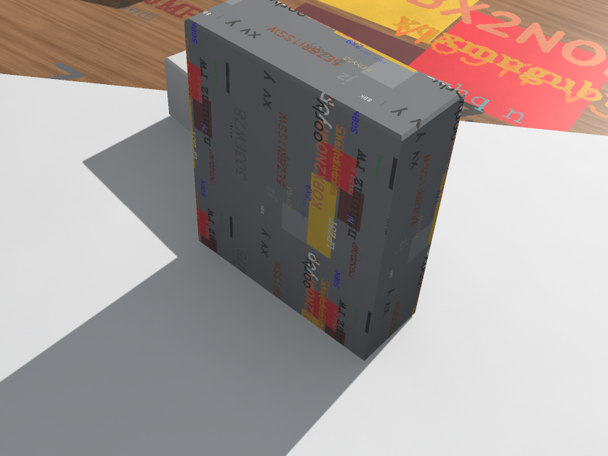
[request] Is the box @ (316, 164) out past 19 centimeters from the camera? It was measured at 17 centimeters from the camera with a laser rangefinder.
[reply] no
